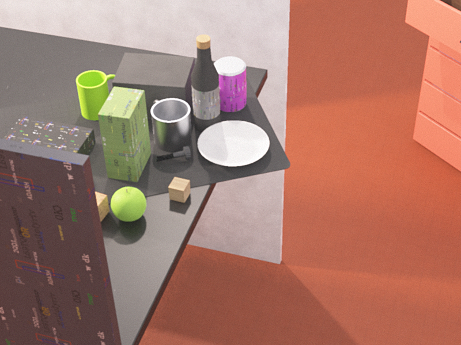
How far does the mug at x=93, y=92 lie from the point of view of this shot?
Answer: 6.1 feet.
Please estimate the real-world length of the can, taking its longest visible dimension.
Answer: 0.4 feet.
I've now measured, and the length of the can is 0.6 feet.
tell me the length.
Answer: 0.6 feet.
